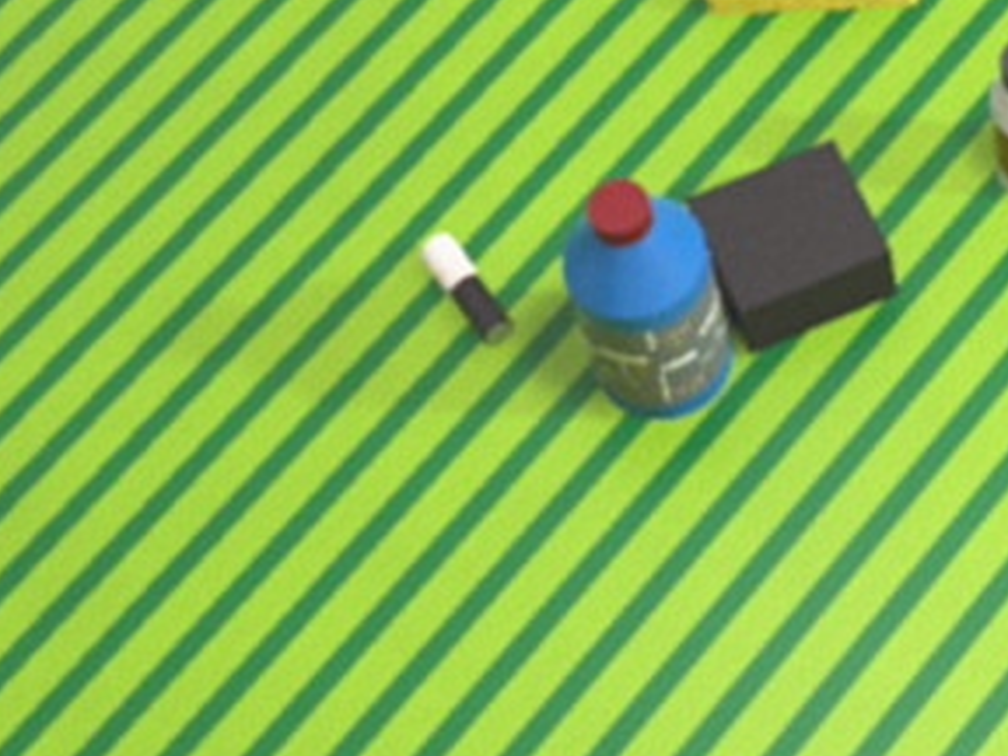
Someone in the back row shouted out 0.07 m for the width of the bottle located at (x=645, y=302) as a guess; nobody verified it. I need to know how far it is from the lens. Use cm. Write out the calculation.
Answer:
Real span ~ 6.6 cm
Opposite edges: (578, 321), (711, 276)
Apparent span = sqrt((711 - 578)**2 + (321 - 276)**2) = 140 px
Focal length ~ 3000 px
Distance = focal length * real span / apparent span = 3000 * 6.6 / 140 = 141.4 cm
